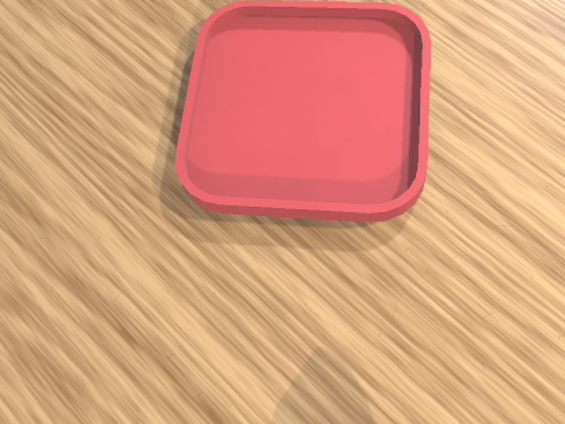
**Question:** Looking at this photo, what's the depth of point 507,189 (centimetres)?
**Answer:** 37.5 cm

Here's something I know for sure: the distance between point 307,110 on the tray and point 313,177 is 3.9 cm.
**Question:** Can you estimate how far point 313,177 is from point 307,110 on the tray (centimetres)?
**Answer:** 3.9 cm

